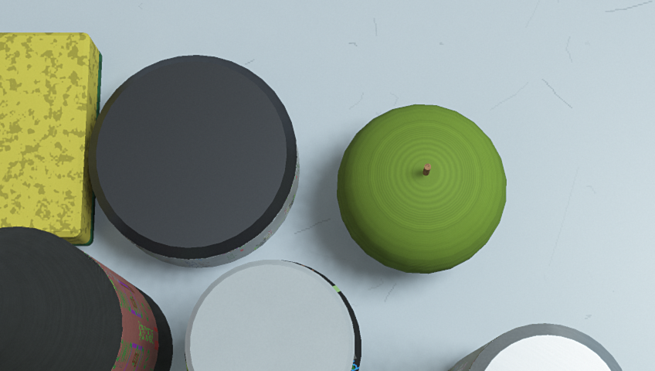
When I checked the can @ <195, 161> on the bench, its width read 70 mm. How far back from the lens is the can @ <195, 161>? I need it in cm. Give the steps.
Real size = 7.0 cm, as given
Opposite edges: (121, 85), (271, 236)
Apparent size = √((271 − 121)² + (236 − 85)²) = 213 px
Focal length ≈ 1200 px
Distance = focal length × real size ÷ apparent size = 1200 × 7.0 ÷ 213 = 39.4 cm
